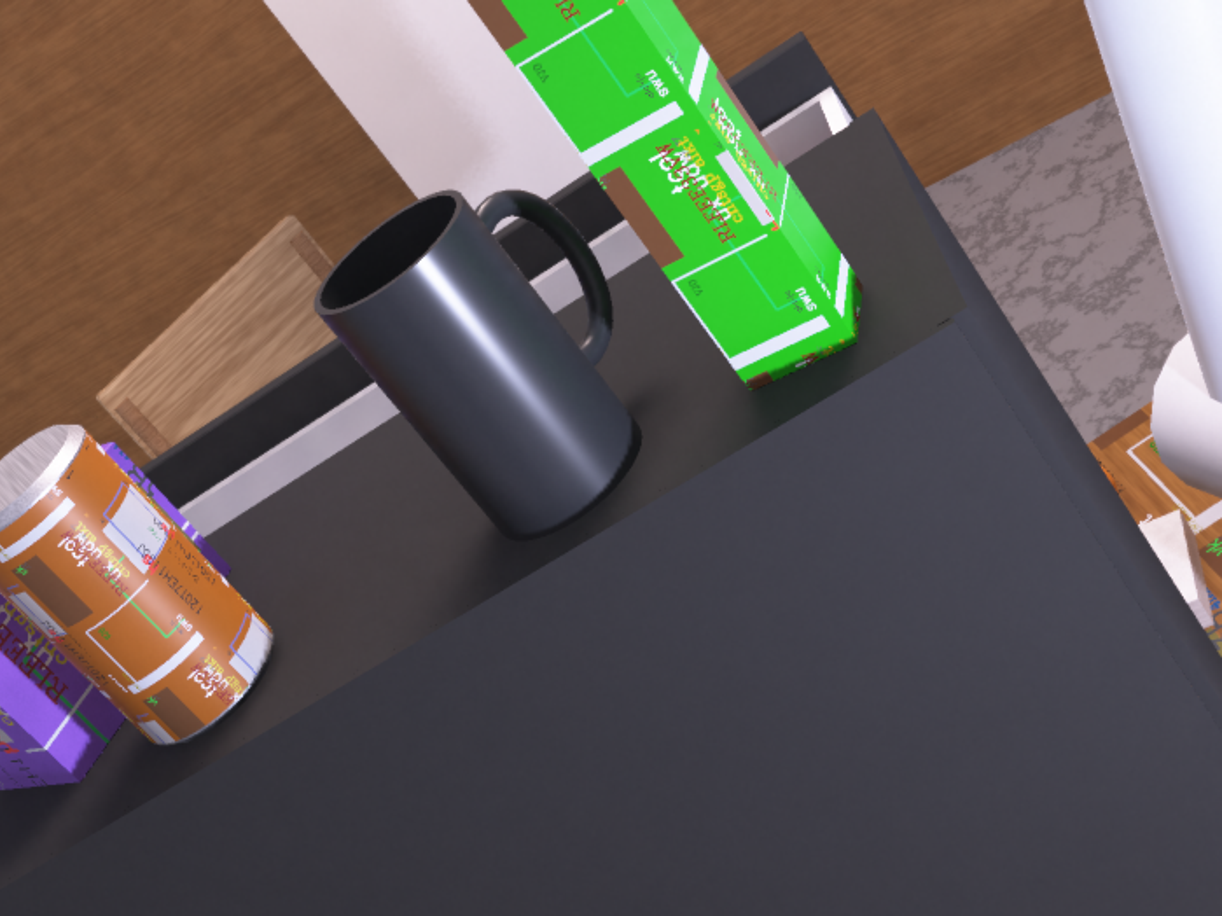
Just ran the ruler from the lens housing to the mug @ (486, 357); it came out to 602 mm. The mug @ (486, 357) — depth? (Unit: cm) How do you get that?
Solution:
Distance from the camera ≈ 60.2 cm (your figure)
There's nothing to calculate: the depth is 60.2 cm.
